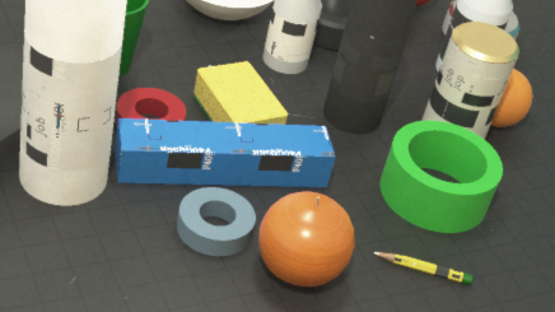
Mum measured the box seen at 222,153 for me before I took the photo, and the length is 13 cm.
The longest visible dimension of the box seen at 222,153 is 13 cm.
